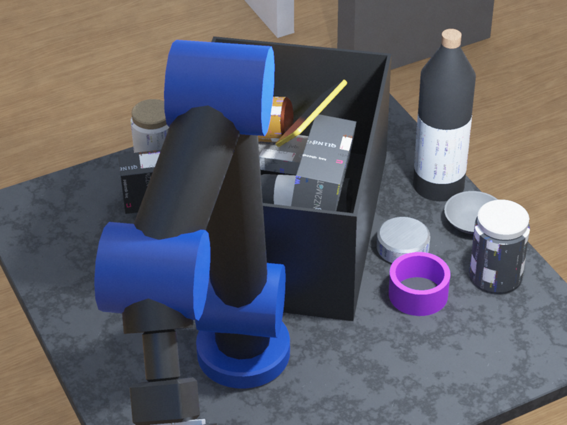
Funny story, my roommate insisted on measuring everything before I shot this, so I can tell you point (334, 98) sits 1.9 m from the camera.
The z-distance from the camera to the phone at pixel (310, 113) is 1.8 m.
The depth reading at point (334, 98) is 1.9 m.
